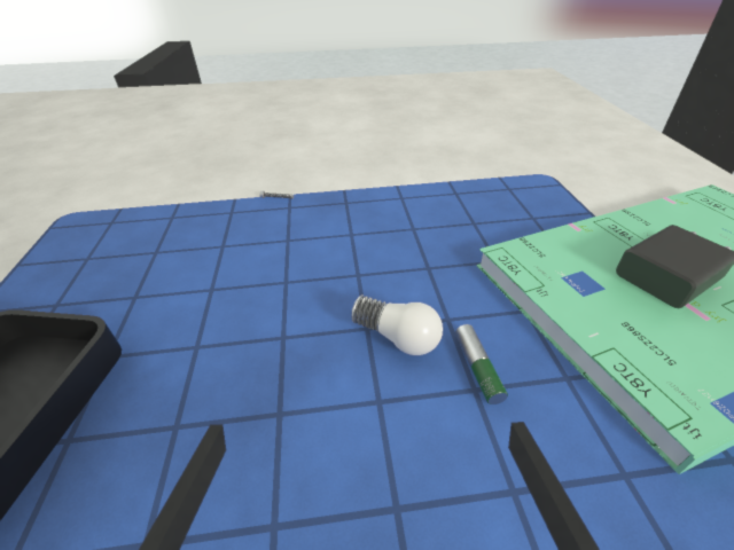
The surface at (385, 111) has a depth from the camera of 516 mm.
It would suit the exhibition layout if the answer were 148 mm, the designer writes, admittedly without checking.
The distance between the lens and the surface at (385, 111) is 516 mm.
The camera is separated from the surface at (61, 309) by 250 mm.
